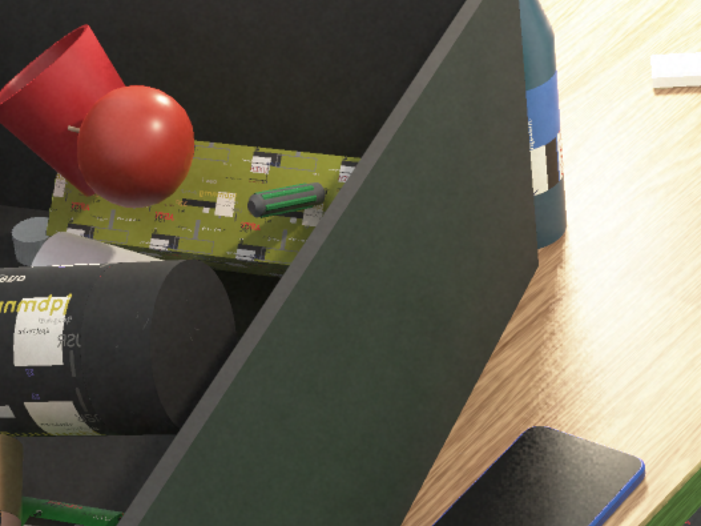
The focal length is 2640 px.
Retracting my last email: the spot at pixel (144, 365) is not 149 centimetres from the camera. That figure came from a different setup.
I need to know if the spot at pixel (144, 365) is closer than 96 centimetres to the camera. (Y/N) N
